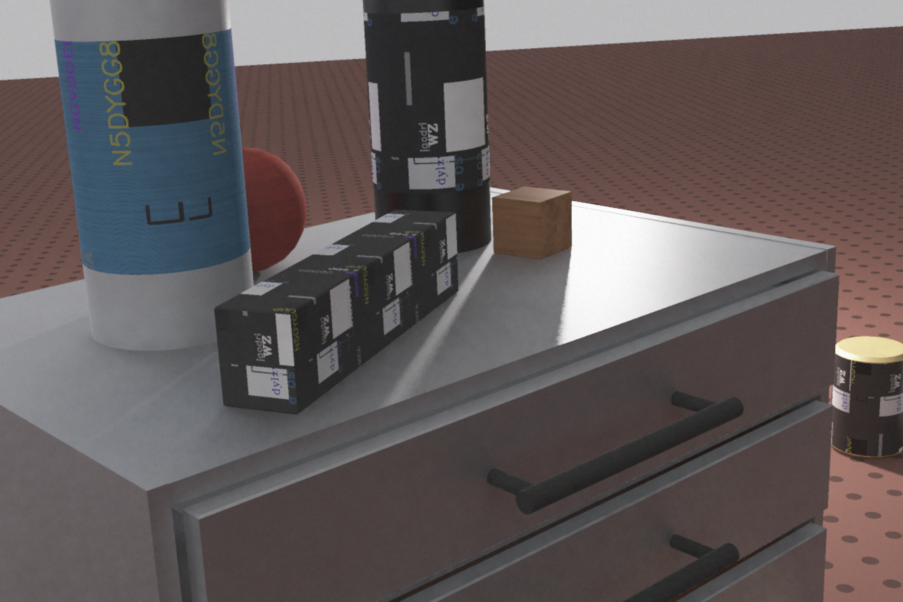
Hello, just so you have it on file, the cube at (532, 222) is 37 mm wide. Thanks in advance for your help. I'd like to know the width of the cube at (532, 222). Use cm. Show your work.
Physical size ≈ 3.7 cm (as stated)
No estimate is needed, so the answer is 3.7 cm.
